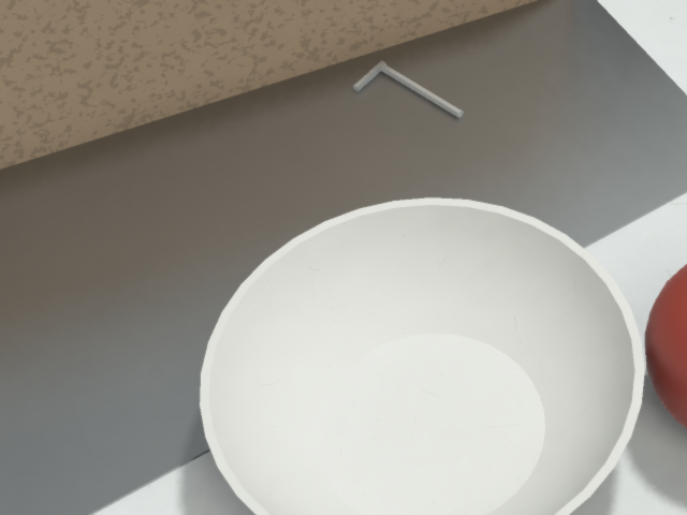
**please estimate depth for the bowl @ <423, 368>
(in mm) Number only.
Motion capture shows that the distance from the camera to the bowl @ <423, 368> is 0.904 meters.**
904

